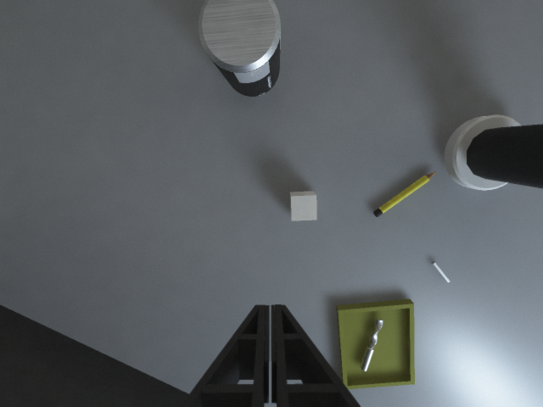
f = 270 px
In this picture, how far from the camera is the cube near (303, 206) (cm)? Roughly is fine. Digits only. 34
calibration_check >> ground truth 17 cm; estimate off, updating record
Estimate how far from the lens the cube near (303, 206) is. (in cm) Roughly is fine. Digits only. 17
